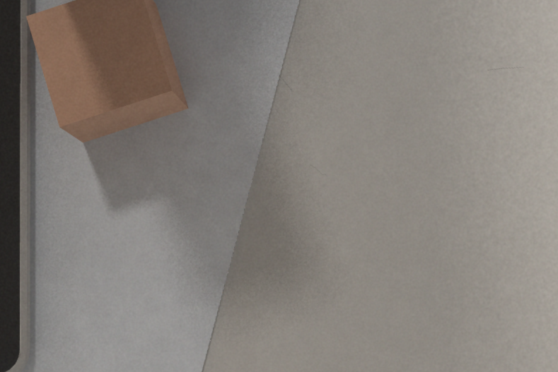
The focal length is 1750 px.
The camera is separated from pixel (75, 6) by 57 cm.
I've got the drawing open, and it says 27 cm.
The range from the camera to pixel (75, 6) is 27 cm.
